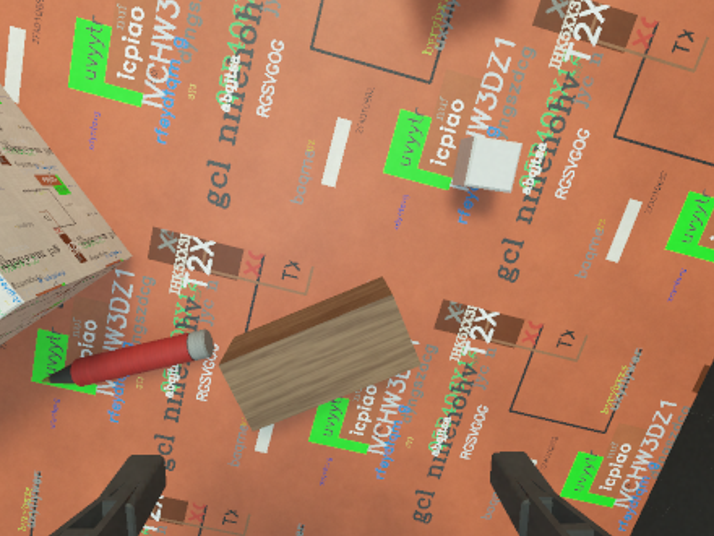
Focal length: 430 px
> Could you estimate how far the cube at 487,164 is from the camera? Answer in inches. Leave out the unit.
8.2
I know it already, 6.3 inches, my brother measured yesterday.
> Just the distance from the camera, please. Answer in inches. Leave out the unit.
6.3
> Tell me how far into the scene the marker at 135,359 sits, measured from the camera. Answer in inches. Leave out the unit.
6.8
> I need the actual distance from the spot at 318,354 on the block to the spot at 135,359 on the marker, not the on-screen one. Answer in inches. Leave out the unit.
3.1
